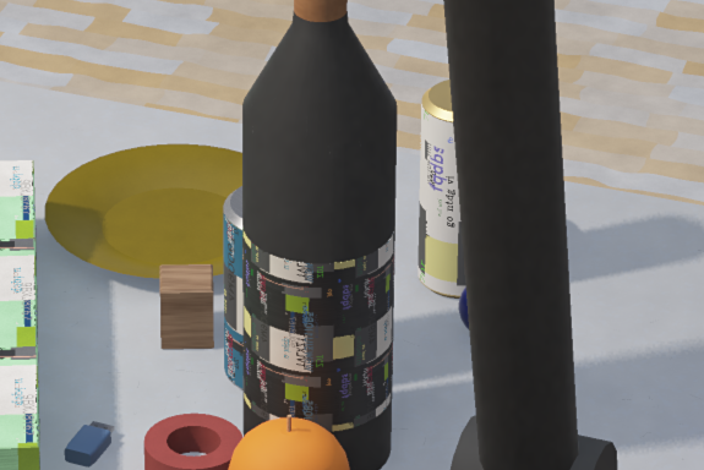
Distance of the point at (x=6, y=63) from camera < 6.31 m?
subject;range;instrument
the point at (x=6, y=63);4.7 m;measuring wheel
Yes
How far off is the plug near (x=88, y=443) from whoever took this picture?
About 2.6 m
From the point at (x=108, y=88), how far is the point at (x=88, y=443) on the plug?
About 2.07 m
